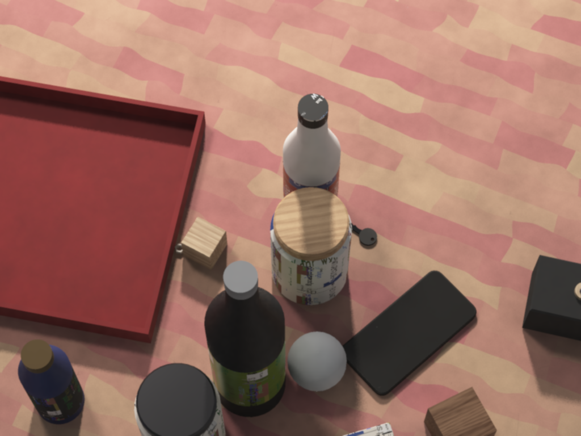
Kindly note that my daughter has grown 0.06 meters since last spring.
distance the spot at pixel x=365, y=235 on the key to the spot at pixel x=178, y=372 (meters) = 0.31
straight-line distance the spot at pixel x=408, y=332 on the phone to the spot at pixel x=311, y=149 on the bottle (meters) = 0.24
